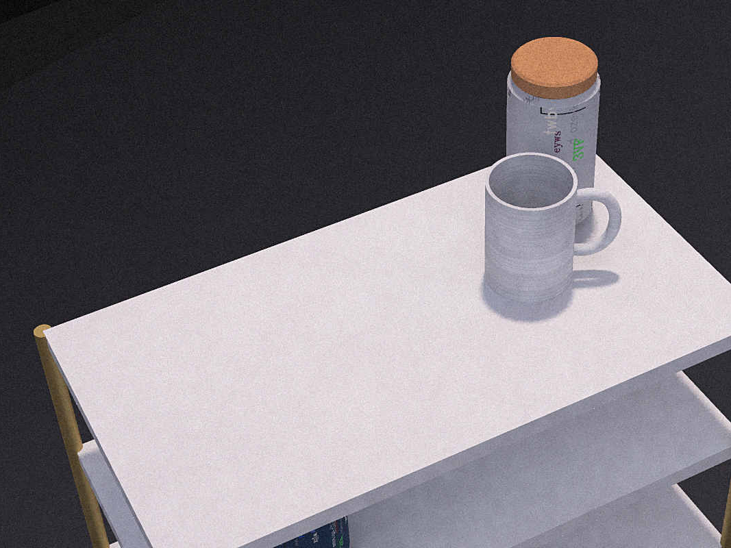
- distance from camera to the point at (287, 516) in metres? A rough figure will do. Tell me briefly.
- I'd estimate 1.07 meters.
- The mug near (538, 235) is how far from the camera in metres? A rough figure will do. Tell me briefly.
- Somewhere near 1.17 meters.
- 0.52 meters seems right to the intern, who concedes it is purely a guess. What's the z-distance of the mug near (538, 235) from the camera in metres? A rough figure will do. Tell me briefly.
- Estimated at 1.17 meters.
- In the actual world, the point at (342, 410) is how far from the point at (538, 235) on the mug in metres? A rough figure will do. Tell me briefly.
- Straight line: 0.2 meters.
